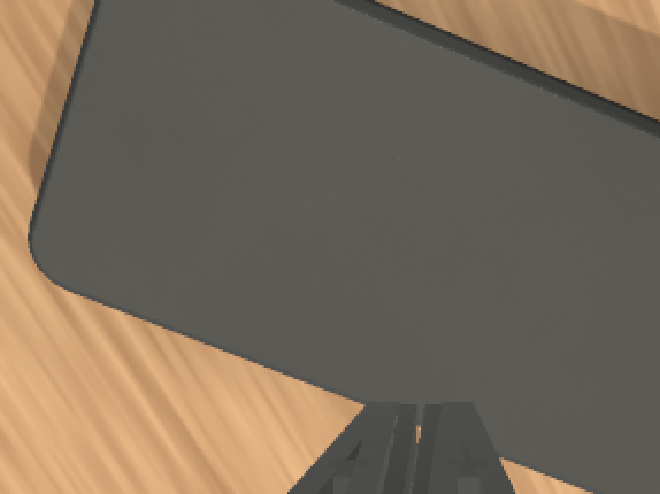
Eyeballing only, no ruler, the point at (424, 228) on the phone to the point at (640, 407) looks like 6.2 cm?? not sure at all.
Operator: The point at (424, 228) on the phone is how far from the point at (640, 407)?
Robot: Roughly 5.6 cm in a straight line.
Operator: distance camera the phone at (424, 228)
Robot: 17.2 cm from the camera.
